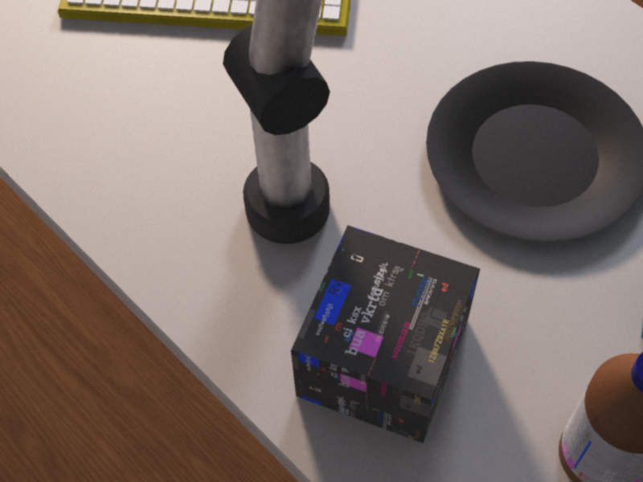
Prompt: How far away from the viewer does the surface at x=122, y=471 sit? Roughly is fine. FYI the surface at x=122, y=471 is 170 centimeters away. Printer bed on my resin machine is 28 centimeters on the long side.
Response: 170 centimeters

